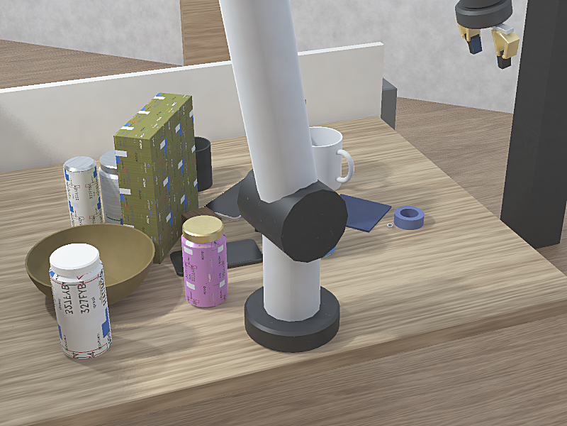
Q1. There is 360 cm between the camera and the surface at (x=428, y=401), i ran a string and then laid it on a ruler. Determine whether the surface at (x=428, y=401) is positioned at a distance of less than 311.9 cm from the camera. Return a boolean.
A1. False

